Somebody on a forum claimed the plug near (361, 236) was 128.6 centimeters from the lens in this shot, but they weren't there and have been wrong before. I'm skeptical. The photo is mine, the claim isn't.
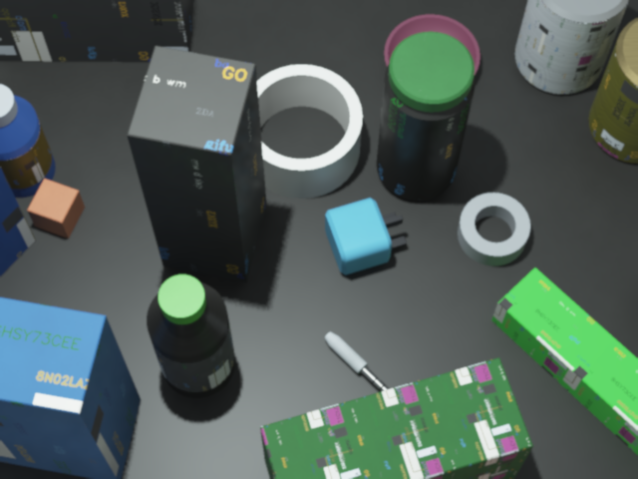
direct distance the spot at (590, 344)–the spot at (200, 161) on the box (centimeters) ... 31.9
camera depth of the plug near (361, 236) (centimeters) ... 93.1
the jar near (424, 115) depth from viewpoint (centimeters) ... 86.4
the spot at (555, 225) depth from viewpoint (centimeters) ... 97.7
